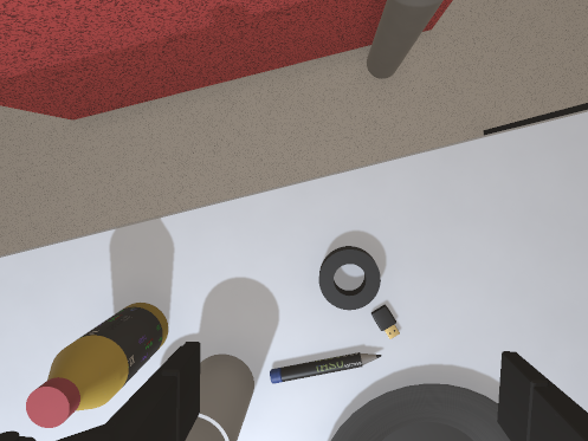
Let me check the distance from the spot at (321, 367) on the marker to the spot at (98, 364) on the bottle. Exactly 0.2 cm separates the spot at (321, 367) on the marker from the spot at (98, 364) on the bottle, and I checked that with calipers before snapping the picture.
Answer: About 0.202m, going by the photo. Is 0.2 cm a typo?
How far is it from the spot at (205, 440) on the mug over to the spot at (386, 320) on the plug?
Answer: around 0.206m
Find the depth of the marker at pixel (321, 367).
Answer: around 0.433m
